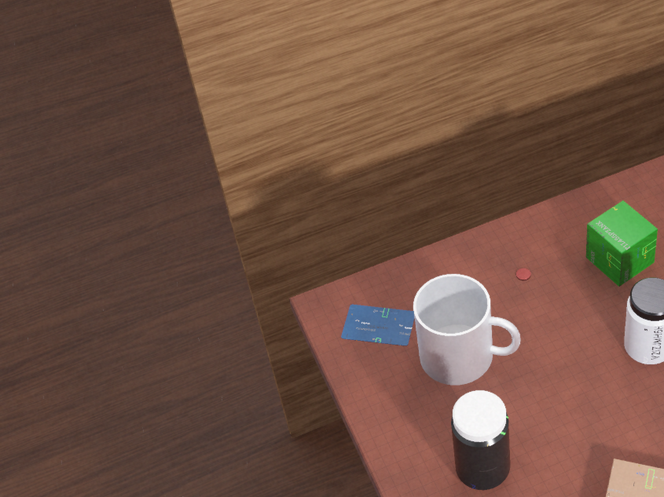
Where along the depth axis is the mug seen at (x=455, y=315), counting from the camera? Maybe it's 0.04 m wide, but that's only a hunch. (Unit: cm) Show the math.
Real size ≈ 10.4 cm
Opposite edges: (420, 354), (489, 303)
Size in the image = √((489 − 420)² + (354 − 303)²) = 86 px
Focal length ≈ 1260 px
Depth = focal length × real size ÷ size in the image = 1260 × 10.4 ÷ 86 = 152.4 cm
